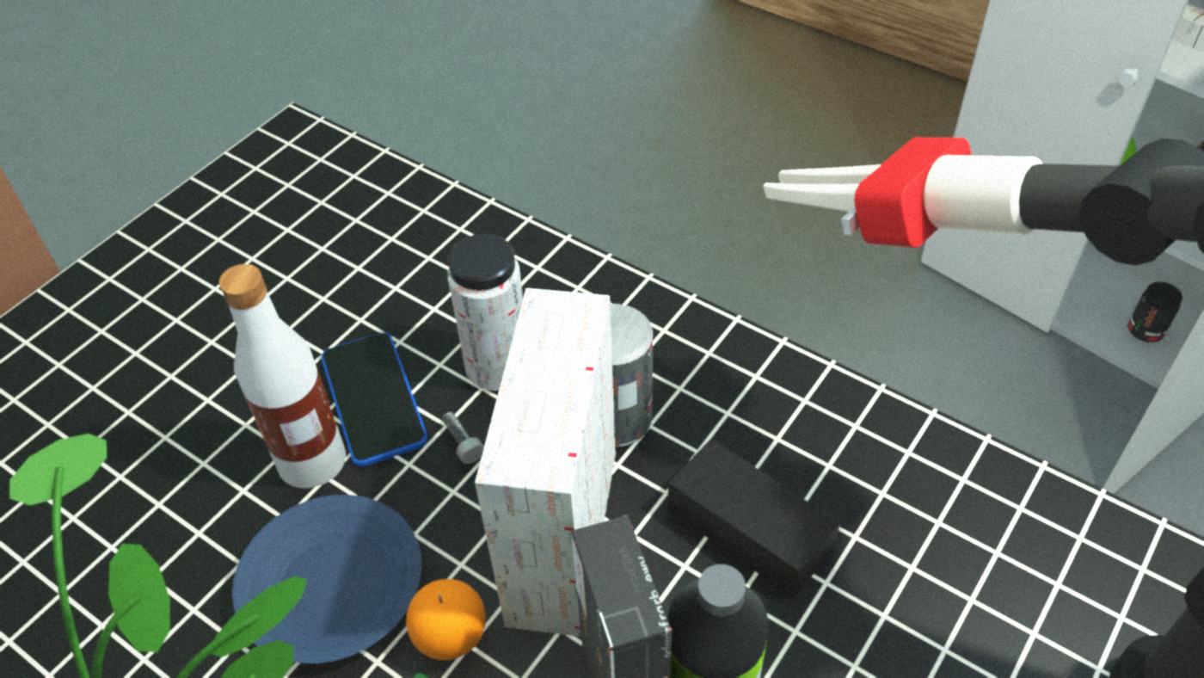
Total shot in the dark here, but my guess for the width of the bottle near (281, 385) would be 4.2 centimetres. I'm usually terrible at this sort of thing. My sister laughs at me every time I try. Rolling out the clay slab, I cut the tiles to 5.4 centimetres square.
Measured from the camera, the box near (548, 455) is 73.8 centimetres away.
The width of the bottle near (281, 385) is 5.8 centimetres.
